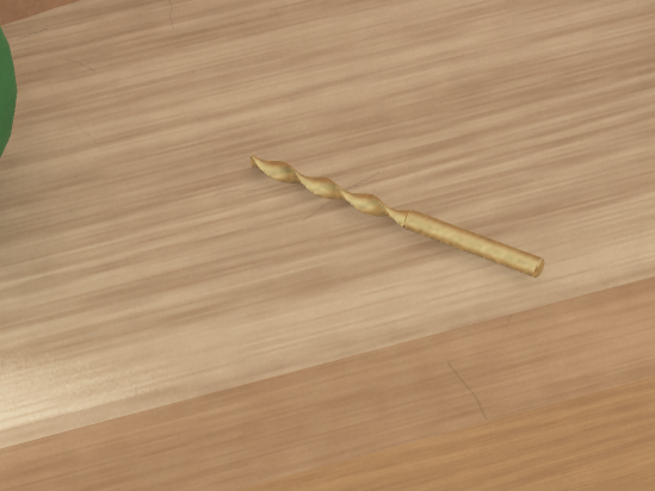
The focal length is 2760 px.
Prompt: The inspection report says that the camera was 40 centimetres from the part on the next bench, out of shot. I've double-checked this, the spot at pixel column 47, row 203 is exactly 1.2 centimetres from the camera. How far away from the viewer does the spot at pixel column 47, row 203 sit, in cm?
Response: I think there's been a mix-up: it looks like 49.7 centimetres, not 1.2 centimetres.

